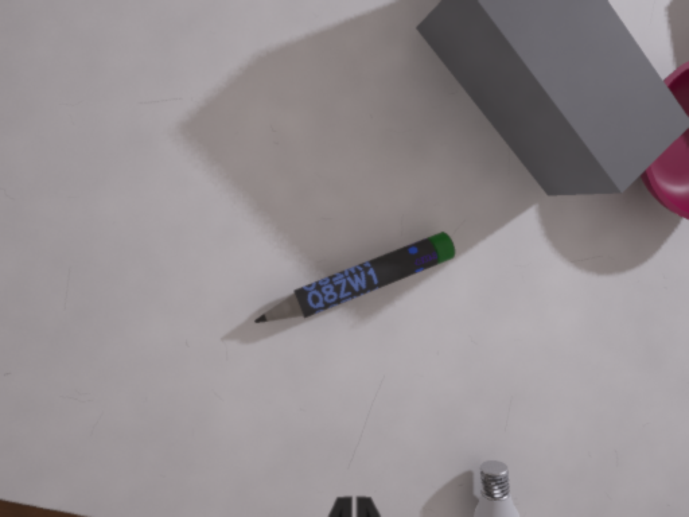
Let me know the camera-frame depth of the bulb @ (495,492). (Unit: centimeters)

about 24.8cm

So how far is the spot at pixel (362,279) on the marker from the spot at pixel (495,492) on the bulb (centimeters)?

about 12.5cm

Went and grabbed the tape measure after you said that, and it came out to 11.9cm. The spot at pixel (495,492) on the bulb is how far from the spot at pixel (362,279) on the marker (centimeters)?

11.9cm

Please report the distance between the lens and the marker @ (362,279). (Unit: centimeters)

about 21.8cm

